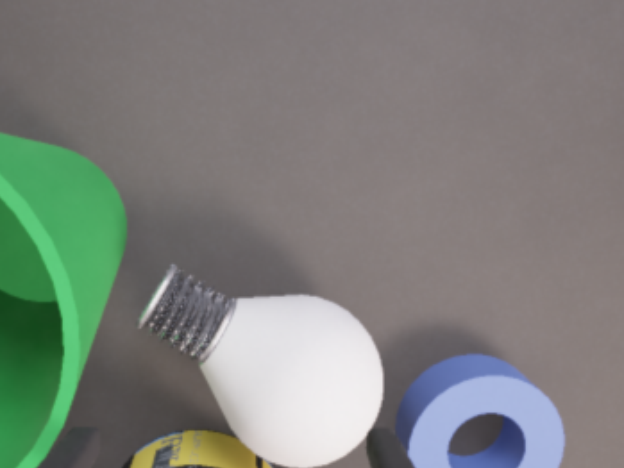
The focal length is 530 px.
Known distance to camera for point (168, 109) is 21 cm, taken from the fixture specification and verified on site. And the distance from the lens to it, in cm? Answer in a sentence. The depth is 21 cm.
